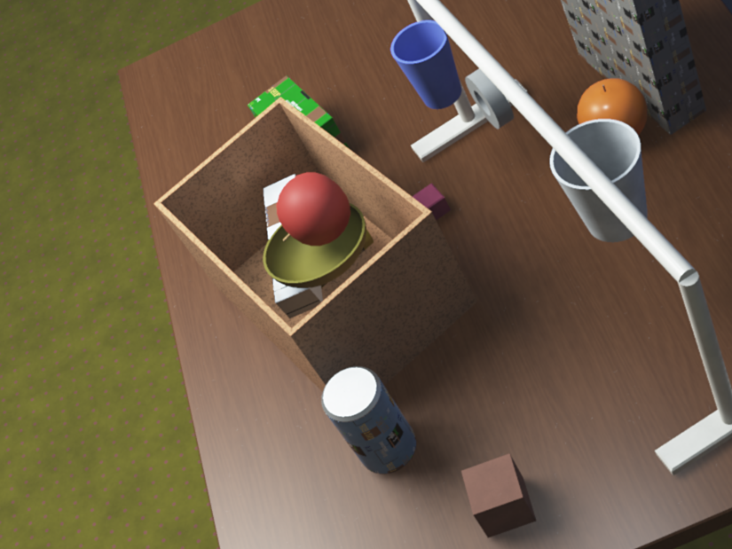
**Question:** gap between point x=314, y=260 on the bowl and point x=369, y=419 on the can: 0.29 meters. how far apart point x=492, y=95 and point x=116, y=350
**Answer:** Straight line: 1.66 meters.

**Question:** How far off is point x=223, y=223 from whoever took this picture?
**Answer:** The depth is 2.07 meters.

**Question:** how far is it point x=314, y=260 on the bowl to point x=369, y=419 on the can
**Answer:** The stated value is 0.29 meters.

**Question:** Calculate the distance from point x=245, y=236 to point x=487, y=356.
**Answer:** I get 0.46 meters.

